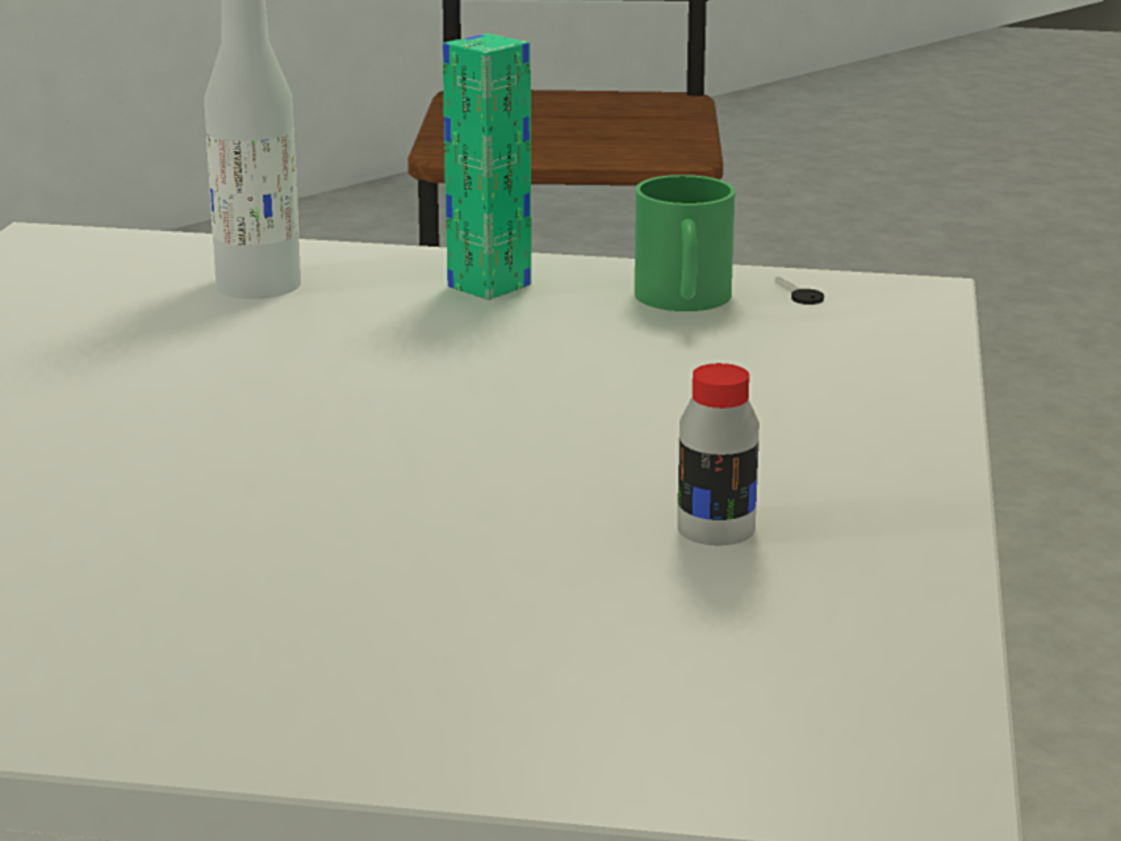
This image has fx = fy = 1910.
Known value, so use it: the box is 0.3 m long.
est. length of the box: 0.3 m
